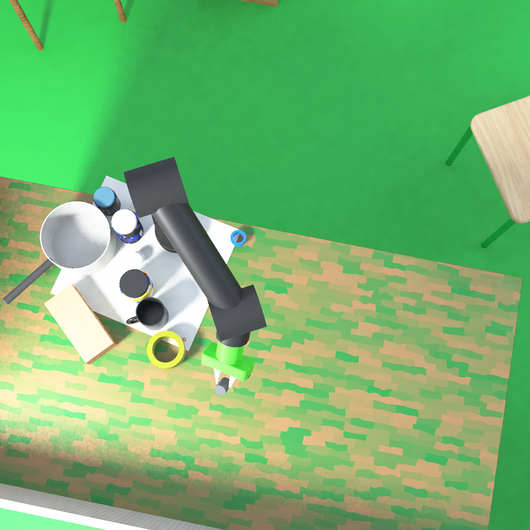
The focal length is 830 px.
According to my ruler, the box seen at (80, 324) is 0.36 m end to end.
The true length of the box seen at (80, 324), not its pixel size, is 0.36 m.
